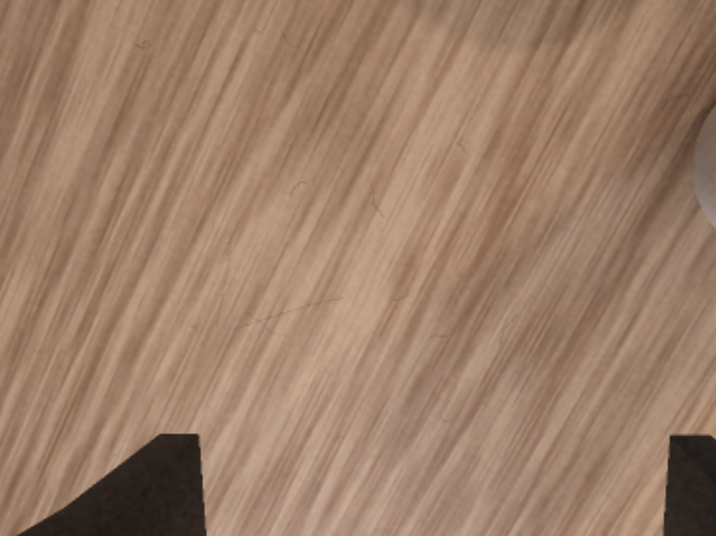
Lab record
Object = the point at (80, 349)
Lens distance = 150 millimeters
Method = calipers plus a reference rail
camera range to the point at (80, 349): 150 millimeters.
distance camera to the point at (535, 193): 130 millimeters.
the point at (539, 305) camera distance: 133 millimeters.
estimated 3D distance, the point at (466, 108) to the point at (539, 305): 48 millimeters.
